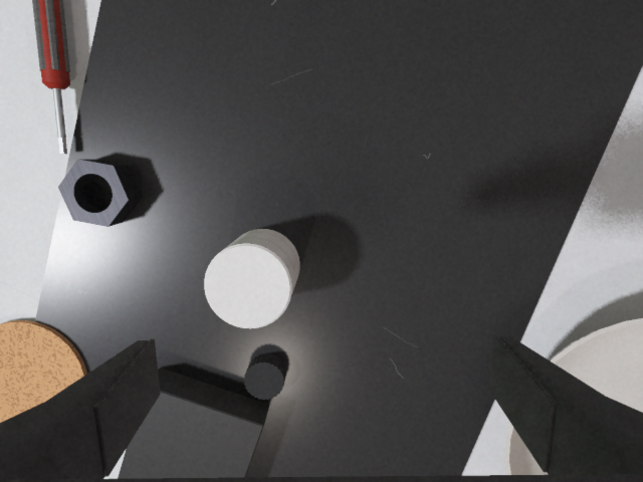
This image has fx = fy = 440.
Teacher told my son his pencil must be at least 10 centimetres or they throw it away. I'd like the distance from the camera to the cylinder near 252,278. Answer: 24.1 centimetres
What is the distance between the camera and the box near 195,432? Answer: 29.1 centimetres
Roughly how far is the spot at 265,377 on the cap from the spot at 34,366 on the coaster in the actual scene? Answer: 16.7 centimetres
